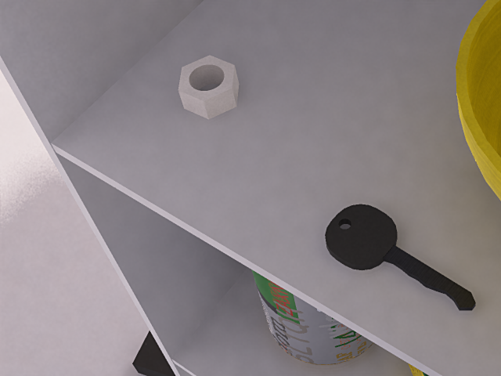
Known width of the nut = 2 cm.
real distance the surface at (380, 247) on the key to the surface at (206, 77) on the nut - 9 cm.
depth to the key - 24 cm.
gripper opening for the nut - 2 cm.
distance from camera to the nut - 28 cm.
